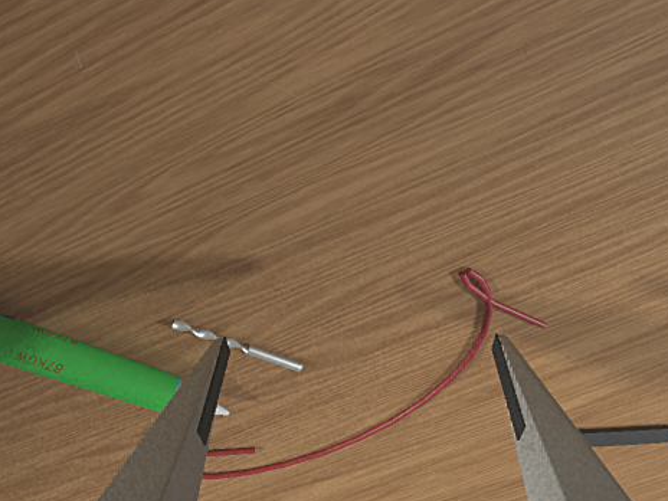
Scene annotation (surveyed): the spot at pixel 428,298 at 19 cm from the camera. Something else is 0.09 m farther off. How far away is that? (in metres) 0.28
